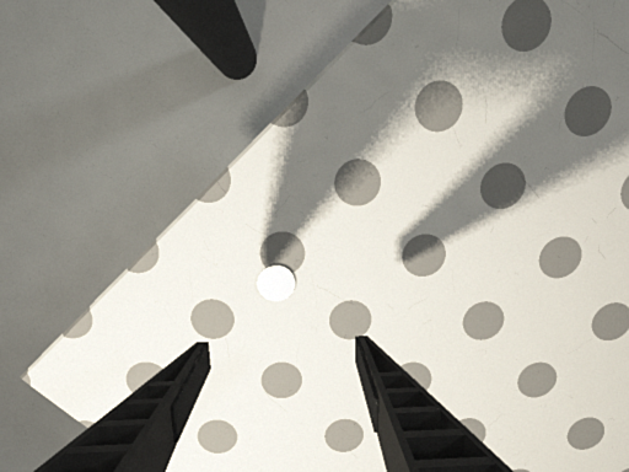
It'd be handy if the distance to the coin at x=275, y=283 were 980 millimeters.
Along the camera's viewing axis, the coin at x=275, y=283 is 191 millimeters out.
